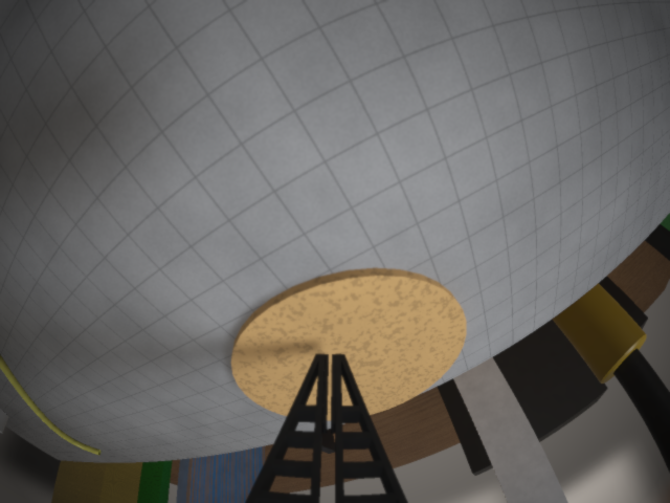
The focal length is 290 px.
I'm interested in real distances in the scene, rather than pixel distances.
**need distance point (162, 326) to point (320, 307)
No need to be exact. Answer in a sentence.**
Between point (162, 326) and point (320, 307), the distance is 6 centimeters.

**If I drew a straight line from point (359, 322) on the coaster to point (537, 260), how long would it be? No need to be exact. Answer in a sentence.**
A string stretched from point (359, 322) on the coaster to point (537, 260) would measure 8 centimeters.

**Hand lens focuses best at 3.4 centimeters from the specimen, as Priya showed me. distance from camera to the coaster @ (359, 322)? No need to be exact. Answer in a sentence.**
The range from the camera to the coaster @ (359, 322) is 10 centimeters.

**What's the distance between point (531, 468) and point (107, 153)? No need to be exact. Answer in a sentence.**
The vector from point (531, 468) to point (107, 153) has a length of 124 centimeters.

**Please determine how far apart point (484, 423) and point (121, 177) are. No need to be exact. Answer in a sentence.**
As the crow flies, point (484, 423) to point (121, 177) is 124 centimeters.

